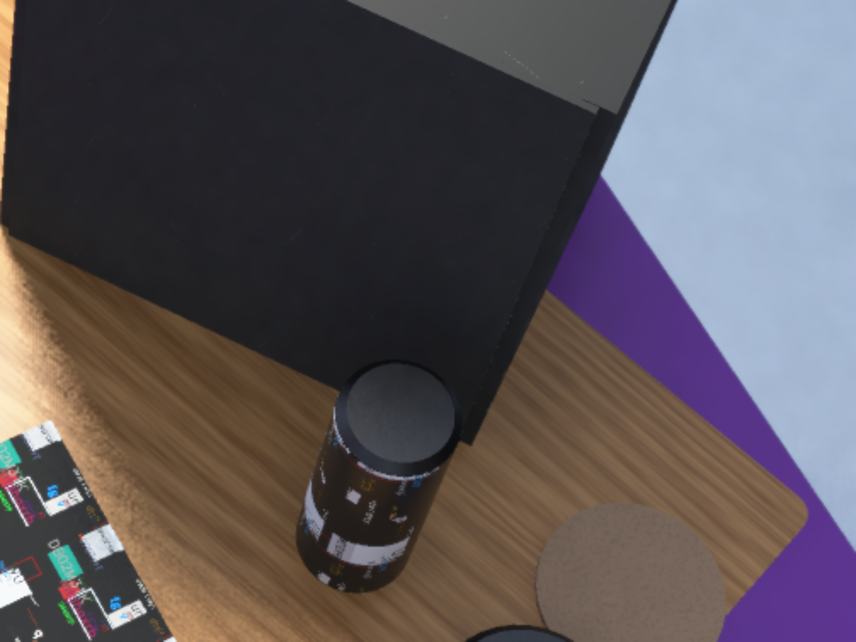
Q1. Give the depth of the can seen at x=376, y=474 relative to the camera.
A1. around 1096 mm

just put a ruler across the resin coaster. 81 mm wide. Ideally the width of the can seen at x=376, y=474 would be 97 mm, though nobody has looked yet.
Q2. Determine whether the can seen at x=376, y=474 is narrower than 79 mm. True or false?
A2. true

